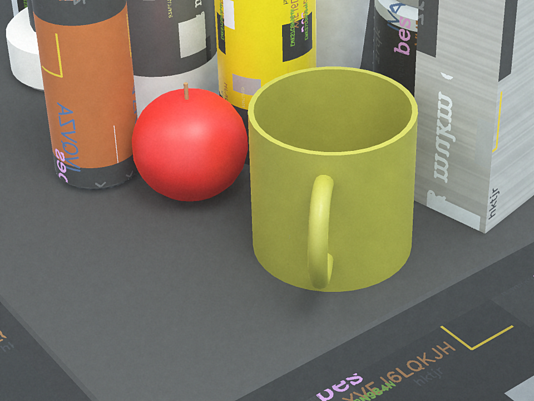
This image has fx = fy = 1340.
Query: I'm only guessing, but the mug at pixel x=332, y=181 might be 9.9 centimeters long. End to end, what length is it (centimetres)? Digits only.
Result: 12.5
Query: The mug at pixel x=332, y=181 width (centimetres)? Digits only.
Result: 8.8
